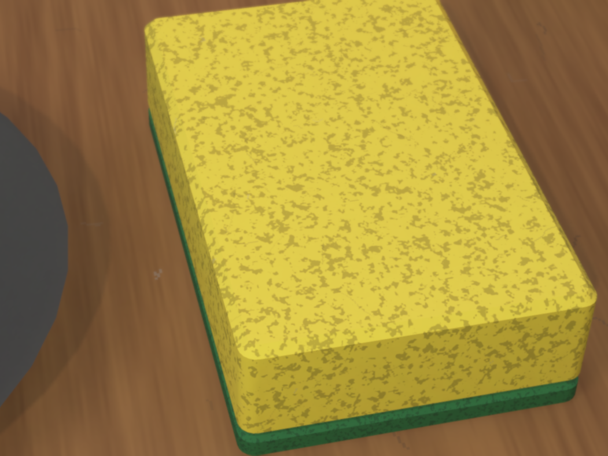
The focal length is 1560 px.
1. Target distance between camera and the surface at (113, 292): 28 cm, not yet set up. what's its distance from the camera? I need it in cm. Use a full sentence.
In camera coordinates, the surface at (113, 292) has a depth of 34.7 cm.
